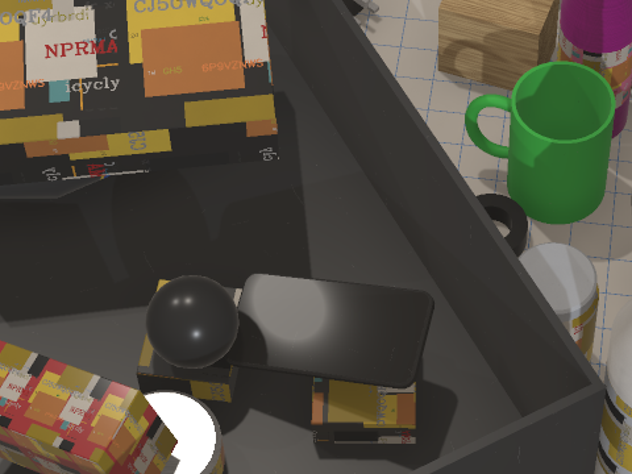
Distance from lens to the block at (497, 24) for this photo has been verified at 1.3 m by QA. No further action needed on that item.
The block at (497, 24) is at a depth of 1.3 m.
